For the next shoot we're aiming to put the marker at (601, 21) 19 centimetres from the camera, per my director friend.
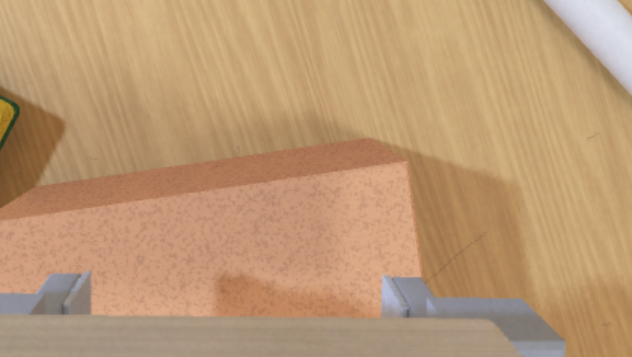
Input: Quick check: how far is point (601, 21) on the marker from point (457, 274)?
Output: 10 centimetres
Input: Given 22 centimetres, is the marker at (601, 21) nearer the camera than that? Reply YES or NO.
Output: NO
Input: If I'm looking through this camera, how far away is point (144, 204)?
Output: 21 centimetres
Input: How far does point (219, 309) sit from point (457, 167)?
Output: 11 centimetres
